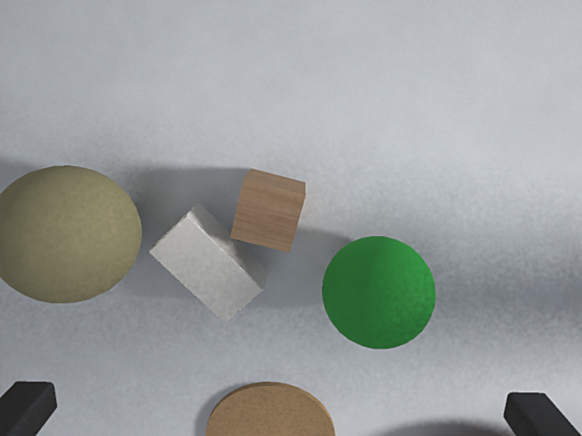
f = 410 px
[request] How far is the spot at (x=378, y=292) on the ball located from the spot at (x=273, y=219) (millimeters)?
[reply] 60
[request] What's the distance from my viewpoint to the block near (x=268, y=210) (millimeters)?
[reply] 199
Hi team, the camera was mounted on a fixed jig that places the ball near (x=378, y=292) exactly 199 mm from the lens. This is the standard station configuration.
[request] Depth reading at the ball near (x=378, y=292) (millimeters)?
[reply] 199
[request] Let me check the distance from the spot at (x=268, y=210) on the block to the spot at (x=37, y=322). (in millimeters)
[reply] 184
